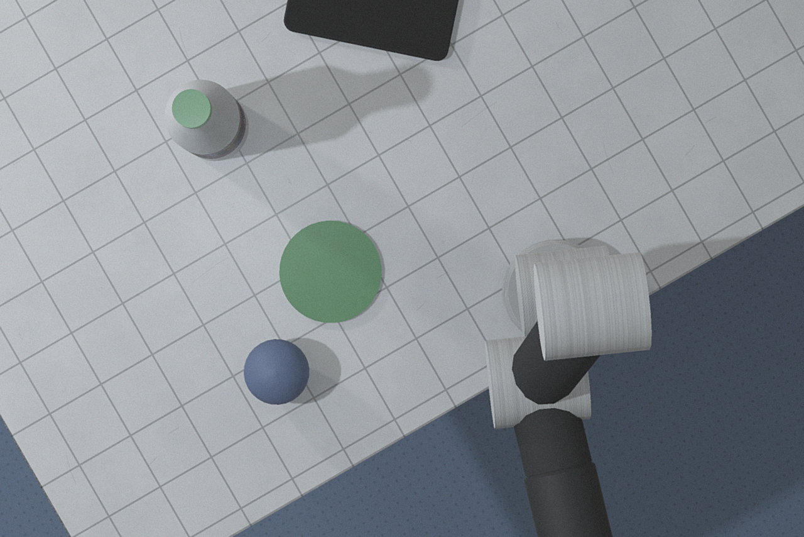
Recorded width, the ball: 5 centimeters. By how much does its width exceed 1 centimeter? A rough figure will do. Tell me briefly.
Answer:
It works out to 4 centimeters.
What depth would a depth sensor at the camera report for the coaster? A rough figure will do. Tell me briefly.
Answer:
The camera sees the coaster at a depth of 185 centimeters.
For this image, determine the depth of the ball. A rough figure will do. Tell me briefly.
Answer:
The ball sits 181 centimeters from the camera.
